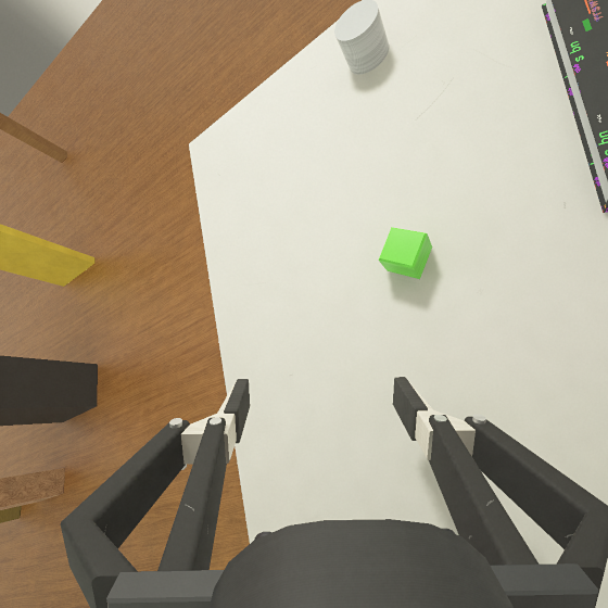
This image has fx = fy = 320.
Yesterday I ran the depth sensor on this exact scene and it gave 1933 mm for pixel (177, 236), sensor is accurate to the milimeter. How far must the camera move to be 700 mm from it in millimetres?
1233 mm
